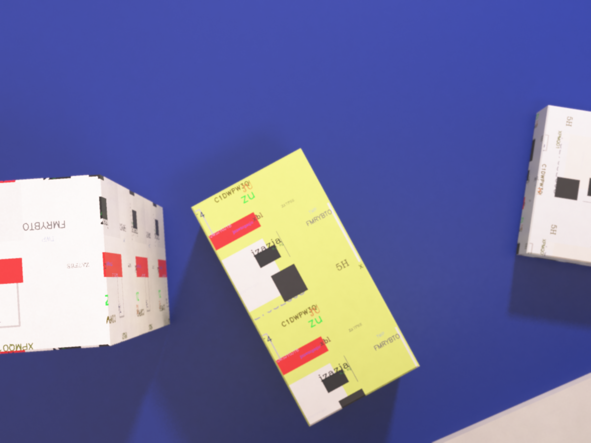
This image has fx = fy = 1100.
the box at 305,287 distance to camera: 54.9 centimeters.
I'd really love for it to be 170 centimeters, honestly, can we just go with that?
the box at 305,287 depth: 54.9 centimeters.
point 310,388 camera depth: 54.6 centimeters.
